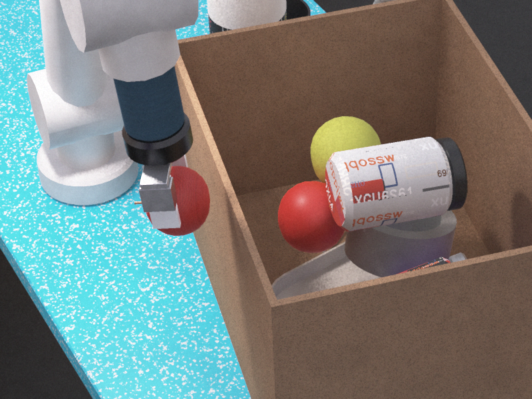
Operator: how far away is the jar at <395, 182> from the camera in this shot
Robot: 1.41 m
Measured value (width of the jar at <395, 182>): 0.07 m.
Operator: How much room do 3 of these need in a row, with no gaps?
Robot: 0.21 m
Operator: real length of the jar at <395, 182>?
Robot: 0.12 m
